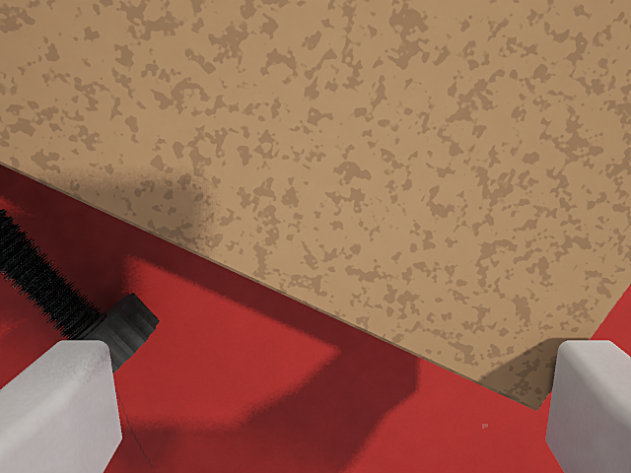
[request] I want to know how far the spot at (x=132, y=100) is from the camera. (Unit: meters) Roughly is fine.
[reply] 0.08 metres.
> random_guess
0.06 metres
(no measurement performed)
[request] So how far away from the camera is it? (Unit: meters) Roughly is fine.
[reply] 0.08 metres.
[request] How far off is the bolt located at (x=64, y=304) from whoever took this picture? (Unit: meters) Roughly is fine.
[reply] 0.11 metres.
